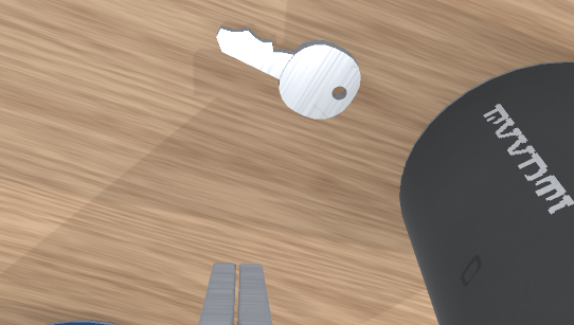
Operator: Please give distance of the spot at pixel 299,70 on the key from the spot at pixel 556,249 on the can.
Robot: 7.7 cm
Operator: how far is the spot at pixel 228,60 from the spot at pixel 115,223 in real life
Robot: 6.6 cm
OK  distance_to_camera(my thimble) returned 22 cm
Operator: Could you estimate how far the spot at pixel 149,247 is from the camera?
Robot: 19.5 cm
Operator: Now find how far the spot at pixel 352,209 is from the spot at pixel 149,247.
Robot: 6.6 cm
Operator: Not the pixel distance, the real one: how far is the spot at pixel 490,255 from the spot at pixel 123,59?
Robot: 10.3 cm
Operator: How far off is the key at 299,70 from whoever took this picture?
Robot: 16.1 cm
